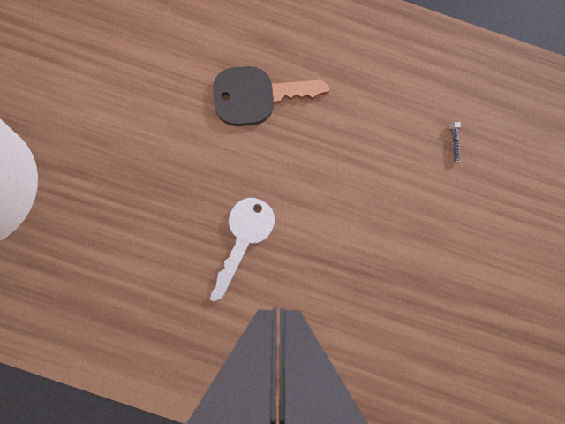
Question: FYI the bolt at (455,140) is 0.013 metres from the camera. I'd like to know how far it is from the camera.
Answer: That 0.013 metres doesn't fit this picture. I'd estimate 0.189 metres.

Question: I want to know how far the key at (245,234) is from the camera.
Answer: 0.176 metres

